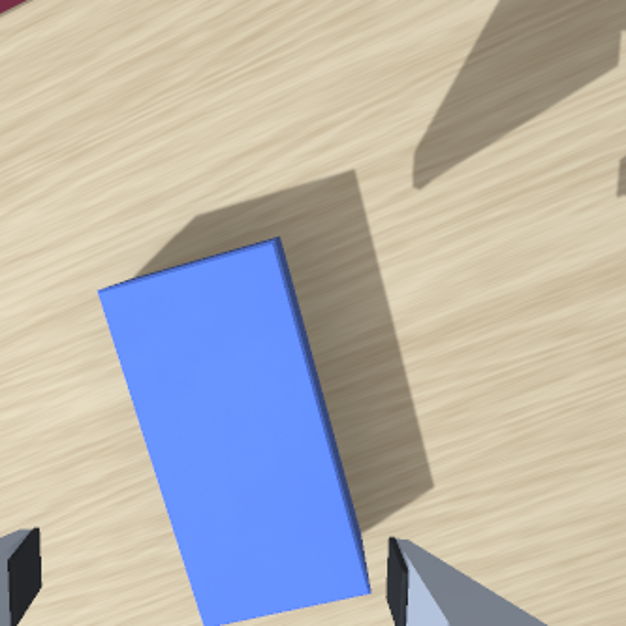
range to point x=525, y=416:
29 cm
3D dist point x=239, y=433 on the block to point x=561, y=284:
14 cm
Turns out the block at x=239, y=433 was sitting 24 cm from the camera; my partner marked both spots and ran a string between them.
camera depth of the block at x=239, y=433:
24 cm
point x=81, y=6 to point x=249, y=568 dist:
22 cm
